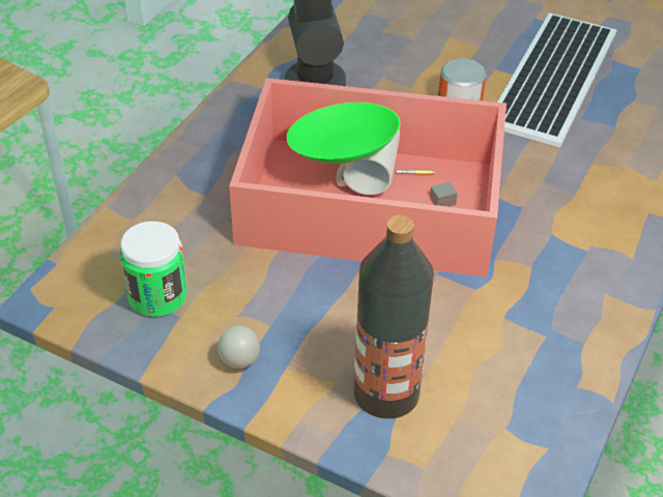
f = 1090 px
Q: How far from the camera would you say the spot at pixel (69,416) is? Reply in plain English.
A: It's roughly 2.2 m from the lens.
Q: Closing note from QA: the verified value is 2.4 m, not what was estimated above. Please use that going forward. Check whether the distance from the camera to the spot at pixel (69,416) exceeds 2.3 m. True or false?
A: True.
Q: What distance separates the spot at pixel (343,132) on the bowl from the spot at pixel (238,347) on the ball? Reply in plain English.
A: Straight line: 0.5 m.
